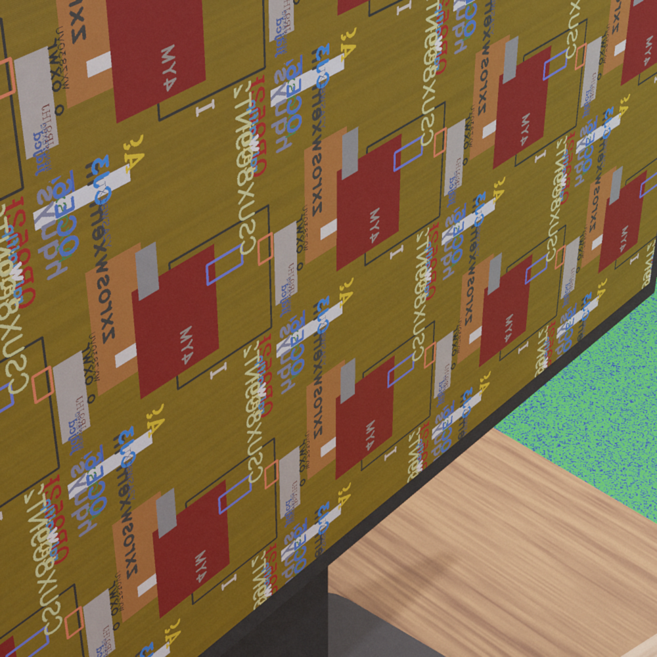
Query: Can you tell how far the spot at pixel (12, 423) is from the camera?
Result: 18.6 in
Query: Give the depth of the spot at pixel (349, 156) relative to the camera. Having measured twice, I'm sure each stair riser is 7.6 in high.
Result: 22.1 in
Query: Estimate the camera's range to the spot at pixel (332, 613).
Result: 32.4 in
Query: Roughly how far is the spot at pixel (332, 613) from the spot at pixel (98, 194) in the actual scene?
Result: 16.3 in
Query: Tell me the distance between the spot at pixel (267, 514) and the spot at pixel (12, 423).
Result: 6.4 in
